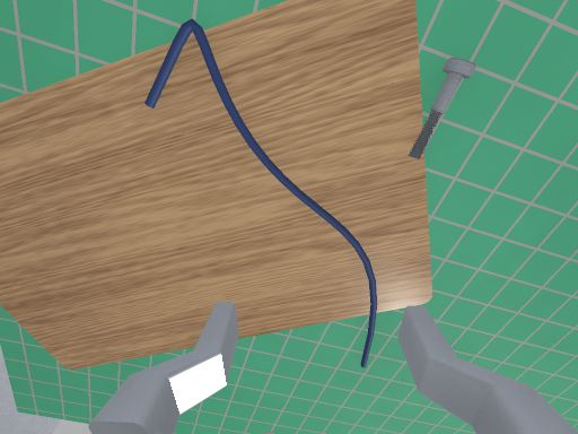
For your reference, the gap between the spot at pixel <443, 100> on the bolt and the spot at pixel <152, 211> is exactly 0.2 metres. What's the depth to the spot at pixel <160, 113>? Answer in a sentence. Seen from the camera, the spot at pixel <160, 113> lies at a depth of 0.168 metres.
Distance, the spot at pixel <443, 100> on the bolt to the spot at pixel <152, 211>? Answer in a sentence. A string stretched from the spot at pixel <443, 100> on the bolt to the spot at pixel <152, 211> would measure 0.2 metres.
